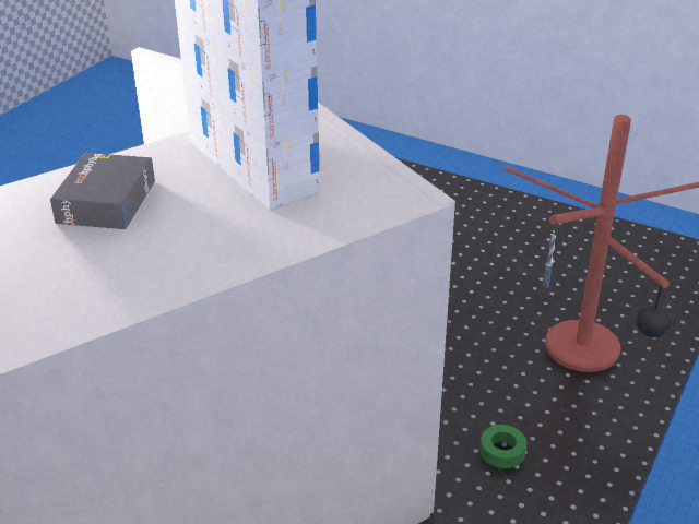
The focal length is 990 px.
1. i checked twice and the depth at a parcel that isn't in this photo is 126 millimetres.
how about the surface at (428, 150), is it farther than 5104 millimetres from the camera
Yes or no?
No
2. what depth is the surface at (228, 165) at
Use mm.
969 millimetres
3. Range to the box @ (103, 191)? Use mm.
902 millimetres
